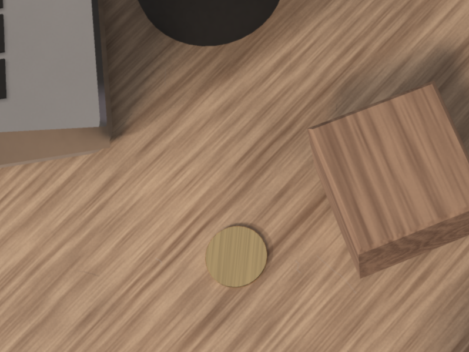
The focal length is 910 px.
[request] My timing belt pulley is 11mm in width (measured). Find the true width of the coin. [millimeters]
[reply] 23
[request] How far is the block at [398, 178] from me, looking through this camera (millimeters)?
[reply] 292
